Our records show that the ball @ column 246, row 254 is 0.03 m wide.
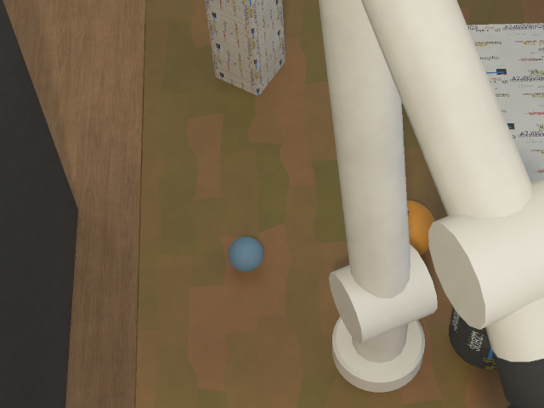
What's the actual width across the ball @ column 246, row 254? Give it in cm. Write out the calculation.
True size = 3.0 cm (as stated)
No estimate is needed, so the answer is 3.0 cm.
